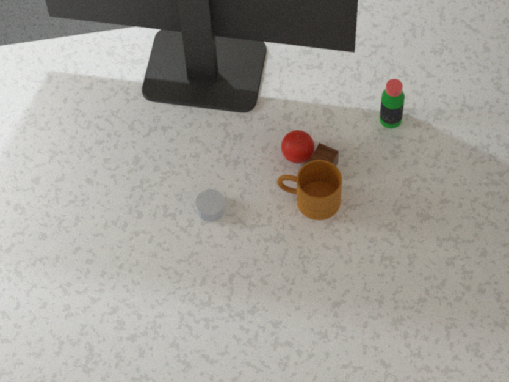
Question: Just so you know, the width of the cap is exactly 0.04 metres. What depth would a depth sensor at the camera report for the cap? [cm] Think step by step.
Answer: Real span = 4.0 cm (your figure)
Edge pixels: (196, 207), (224, 203)
Span in pixels = √((224 − 196)² + (207 − 203)²) = 28 px
Focal length ≈ 1330 px
Distance = focal length × real span ÷ span in pixels = 1330 × 4.0 ÷ 28 = 190.0 cm
